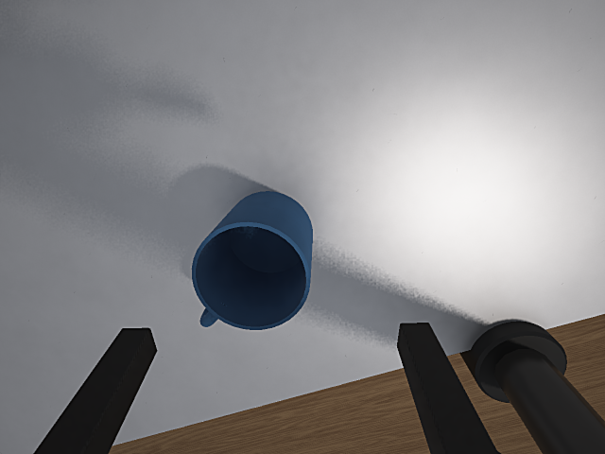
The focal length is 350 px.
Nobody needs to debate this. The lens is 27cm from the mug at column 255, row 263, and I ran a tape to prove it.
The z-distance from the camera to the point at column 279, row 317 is 20.6cm.
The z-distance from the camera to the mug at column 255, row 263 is 27cm.
